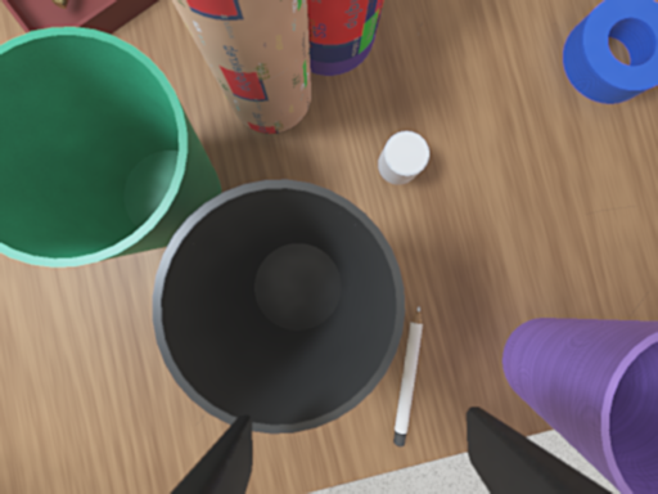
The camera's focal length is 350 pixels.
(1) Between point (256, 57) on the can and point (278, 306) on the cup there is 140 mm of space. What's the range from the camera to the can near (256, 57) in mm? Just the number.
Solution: 145
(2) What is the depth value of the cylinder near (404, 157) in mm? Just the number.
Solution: 208
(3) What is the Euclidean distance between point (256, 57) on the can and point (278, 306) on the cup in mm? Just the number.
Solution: 140
